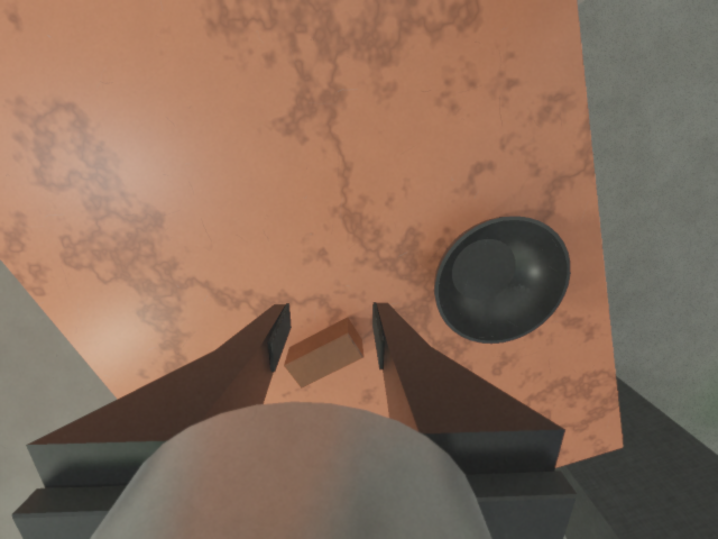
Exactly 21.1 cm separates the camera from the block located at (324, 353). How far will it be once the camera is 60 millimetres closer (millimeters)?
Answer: That would be 151 millimetres.
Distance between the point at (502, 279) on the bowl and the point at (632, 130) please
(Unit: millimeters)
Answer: I get 886 millimetres.
